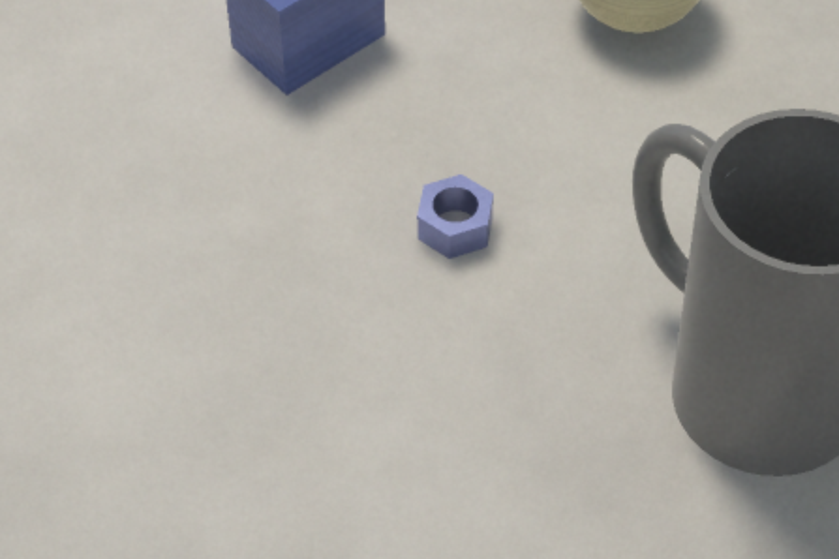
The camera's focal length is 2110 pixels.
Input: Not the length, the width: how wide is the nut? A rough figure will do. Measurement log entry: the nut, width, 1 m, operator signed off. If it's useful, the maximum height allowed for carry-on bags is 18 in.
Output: 1 m can't be right. It looks like about 1 in.
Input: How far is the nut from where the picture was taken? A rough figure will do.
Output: Its depth is about 31 in.
